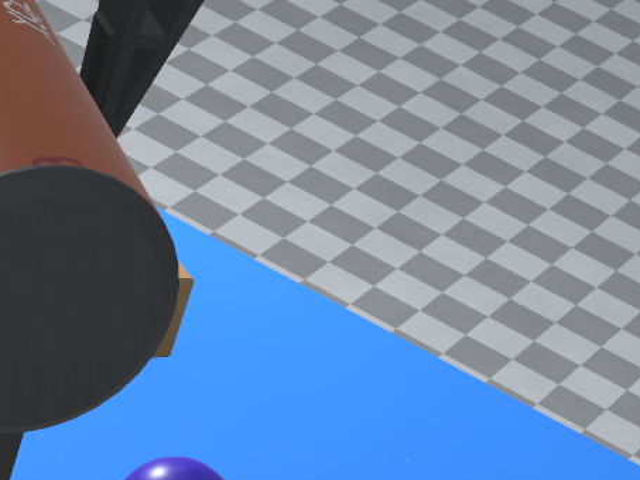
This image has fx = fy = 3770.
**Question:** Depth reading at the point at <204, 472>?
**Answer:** Approx. 1.15 m.

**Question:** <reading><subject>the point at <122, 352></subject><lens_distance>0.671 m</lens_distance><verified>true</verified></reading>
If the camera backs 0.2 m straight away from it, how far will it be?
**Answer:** 0.871 m.

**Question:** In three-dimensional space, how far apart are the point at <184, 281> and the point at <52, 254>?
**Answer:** Approx. 0.649 m.

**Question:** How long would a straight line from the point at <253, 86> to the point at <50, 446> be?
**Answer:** Approx. 1.844 m.

